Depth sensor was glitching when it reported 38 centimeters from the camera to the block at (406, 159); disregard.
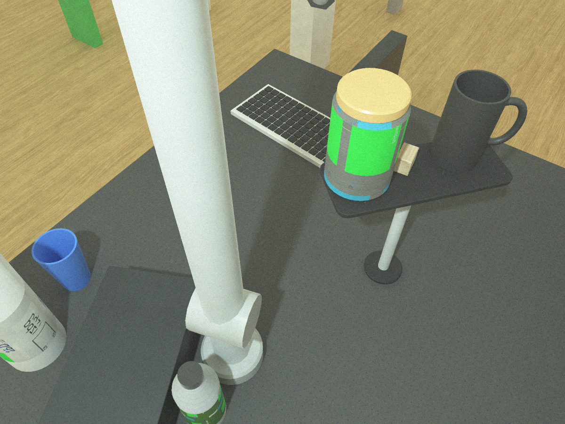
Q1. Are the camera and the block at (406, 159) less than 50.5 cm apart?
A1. no

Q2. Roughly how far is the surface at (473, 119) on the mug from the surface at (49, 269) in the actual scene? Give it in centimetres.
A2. Around 64 cm.

